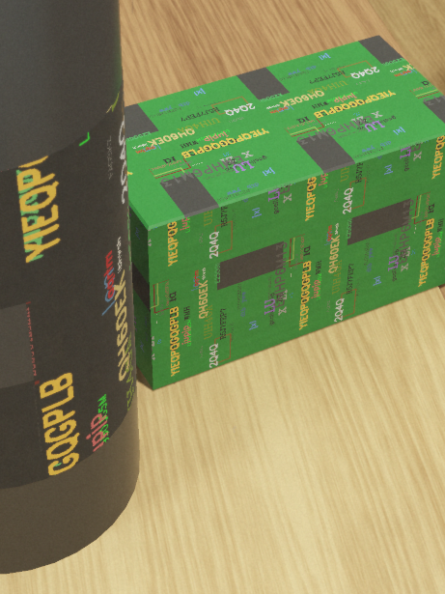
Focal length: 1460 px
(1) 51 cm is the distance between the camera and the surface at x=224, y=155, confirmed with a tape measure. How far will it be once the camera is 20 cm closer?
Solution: 31 cm.
